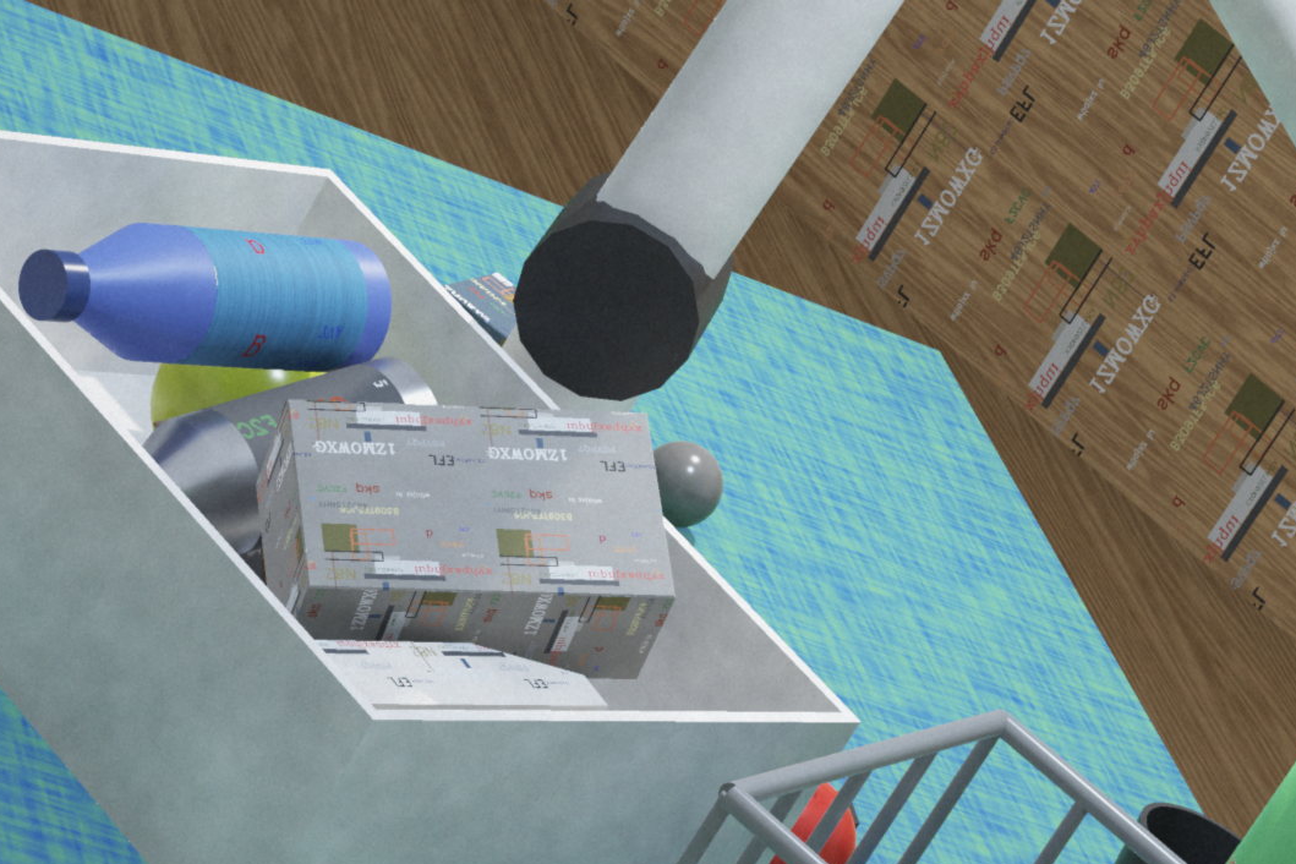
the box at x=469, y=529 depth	2.2 meters
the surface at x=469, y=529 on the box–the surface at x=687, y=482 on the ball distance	0.45 meters
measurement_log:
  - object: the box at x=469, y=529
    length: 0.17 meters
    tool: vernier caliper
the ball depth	2.68 meters
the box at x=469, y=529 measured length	0.17 meters
